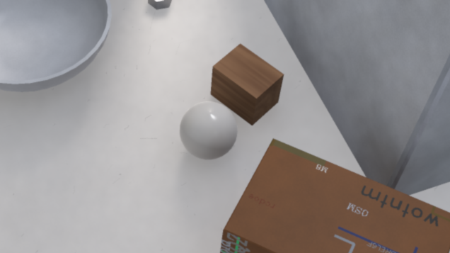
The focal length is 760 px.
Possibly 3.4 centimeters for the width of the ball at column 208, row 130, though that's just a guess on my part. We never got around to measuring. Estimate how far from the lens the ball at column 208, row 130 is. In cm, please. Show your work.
Actual size ≈ 4.1 cm
Edges: (180, 130), (237, 130)
Size in pixels = 237 − 180 = 57 px
Depth = focal length × actual size / size in pixels = 760 × 4.1 / 57 = 54.7 cm
